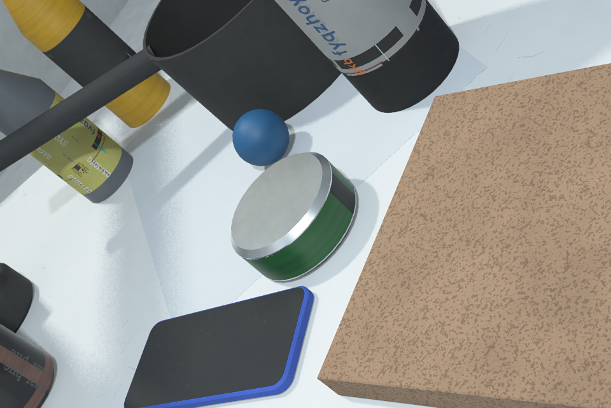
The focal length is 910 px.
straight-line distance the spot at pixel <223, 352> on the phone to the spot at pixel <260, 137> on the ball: 16.8 cm.
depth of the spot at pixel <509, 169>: 48.8 cm.
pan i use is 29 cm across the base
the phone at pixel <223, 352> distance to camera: 57.8 cm.
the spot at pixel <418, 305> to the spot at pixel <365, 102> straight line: 22.9 cm.
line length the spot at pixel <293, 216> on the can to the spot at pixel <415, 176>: 8.2 cm.
